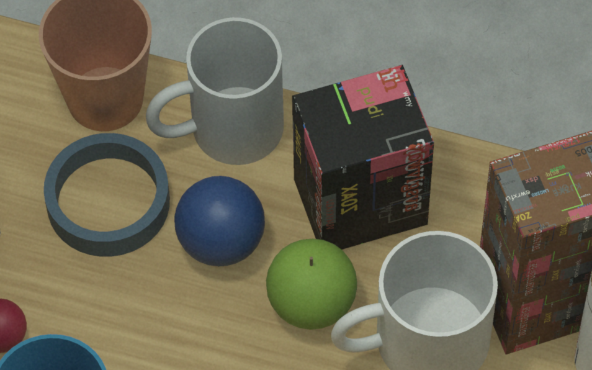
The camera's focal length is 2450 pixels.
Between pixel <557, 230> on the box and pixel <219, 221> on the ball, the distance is 0.27 metres.
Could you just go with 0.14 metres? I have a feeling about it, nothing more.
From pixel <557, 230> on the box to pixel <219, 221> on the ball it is 0.27 metres.
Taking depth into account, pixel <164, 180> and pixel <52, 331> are 0.14 metres apart.
